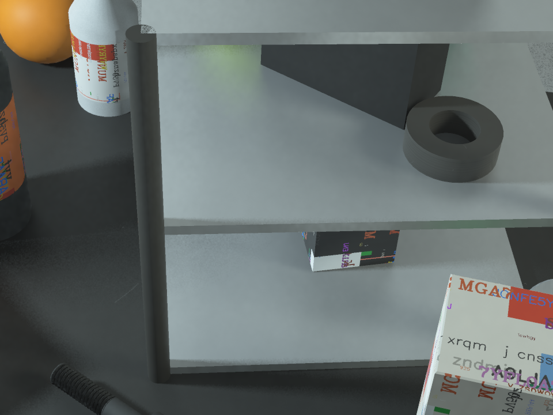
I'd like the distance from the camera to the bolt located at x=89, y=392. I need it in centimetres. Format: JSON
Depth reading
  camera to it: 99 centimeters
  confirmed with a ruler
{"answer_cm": 99}
